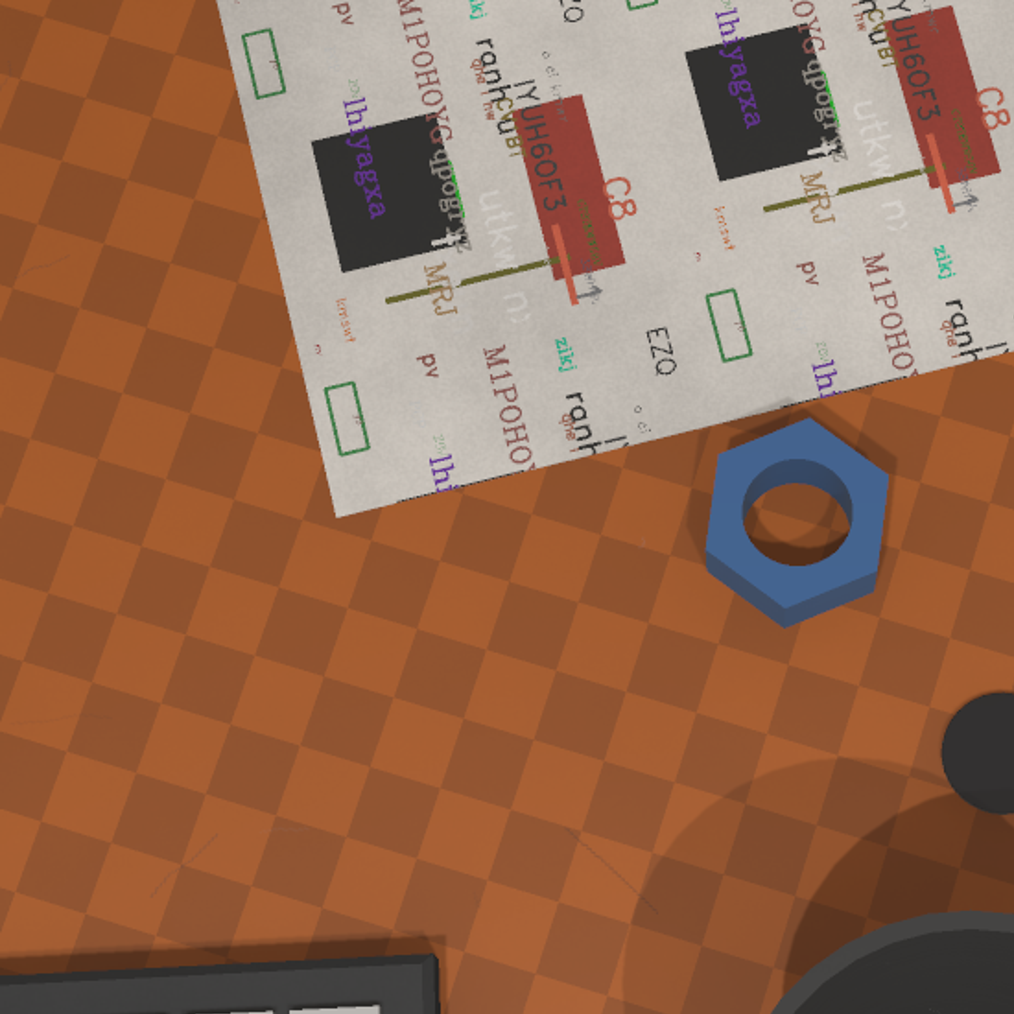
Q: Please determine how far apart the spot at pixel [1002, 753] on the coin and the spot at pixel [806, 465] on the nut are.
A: 65 millimeters
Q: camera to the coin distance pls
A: 582 millimeters
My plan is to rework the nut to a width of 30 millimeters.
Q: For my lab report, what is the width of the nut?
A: 32 millimeters
